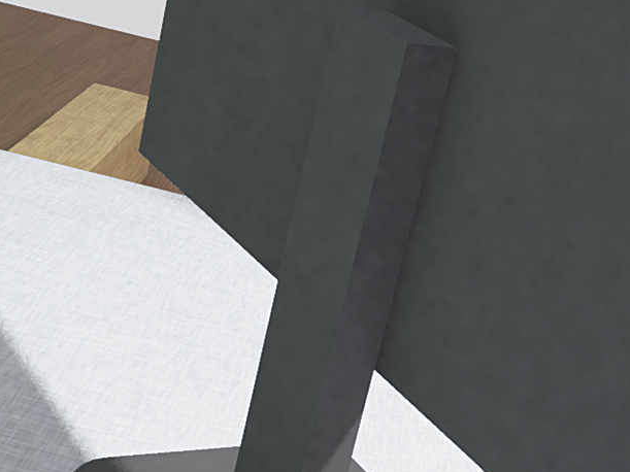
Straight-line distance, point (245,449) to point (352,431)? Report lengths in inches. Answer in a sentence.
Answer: That's roughly 2.6 in.
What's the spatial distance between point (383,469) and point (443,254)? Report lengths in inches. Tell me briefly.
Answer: About 10.5 in, straight-line.
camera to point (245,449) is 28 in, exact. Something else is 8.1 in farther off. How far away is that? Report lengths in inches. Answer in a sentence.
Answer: It works out to 36.1 in.
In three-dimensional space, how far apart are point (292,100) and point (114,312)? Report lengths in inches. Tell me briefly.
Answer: Straight line: 12.5 in.
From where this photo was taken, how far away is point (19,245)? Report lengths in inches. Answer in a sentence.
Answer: That's 42 in.
